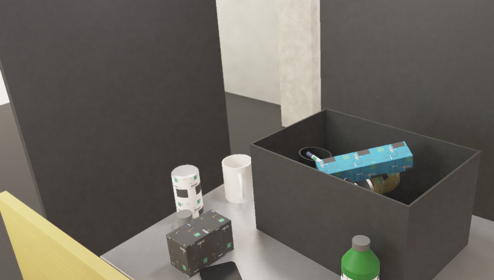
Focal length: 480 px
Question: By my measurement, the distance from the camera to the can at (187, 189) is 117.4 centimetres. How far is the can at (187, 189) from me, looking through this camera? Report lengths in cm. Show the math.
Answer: Distance from the camera ≈ 117.4 cm (your figure)
So the depth is 117.4 cm.
